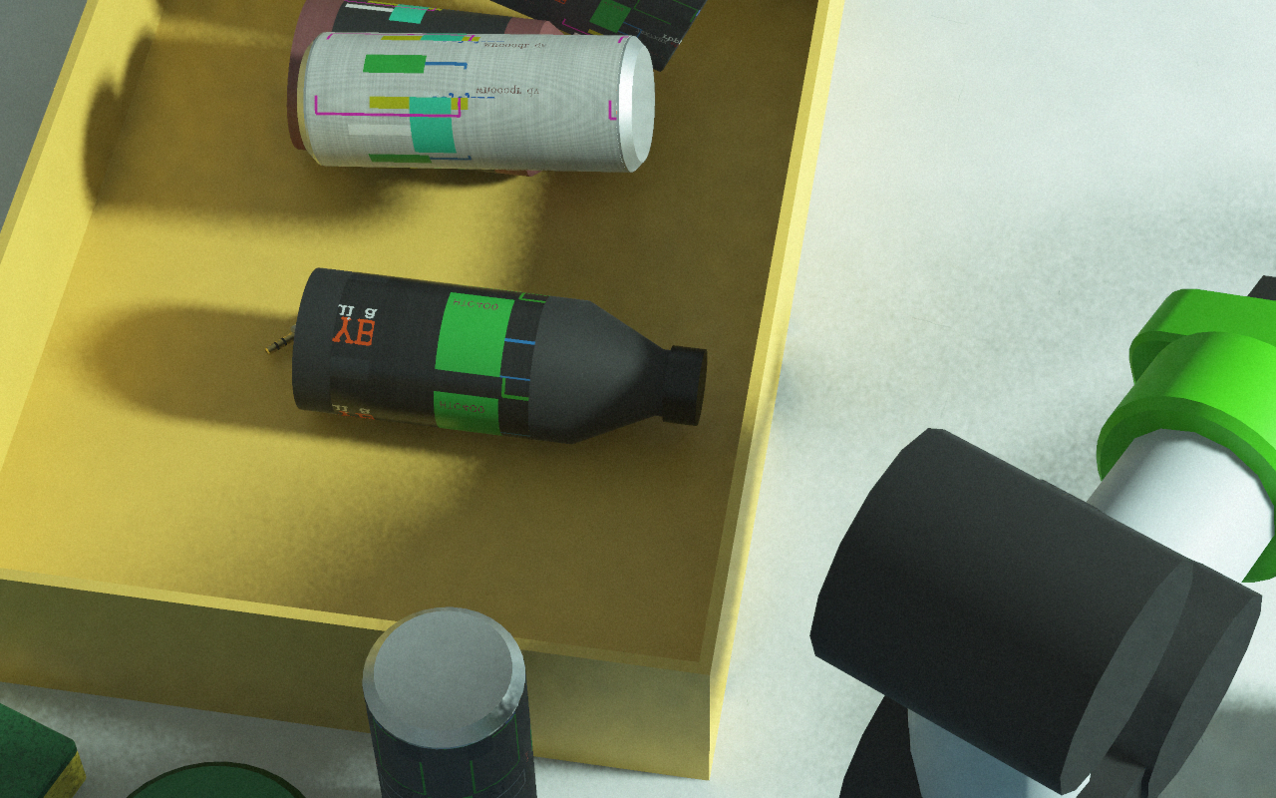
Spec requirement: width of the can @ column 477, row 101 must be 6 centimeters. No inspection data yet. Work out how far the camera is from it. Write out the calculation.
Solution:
Physical span ≈ 5.2 cm
Edge pixels: (475, 169), (476, 34)
Span in pixels = √((476 - 475)² + (169 - 34)²) = 135 px
Focal length ≈ 3020 px
Distance from the camera = focal length × physical span / span in pixels = 3020 × 5.2 / 135 = 116.3 cm
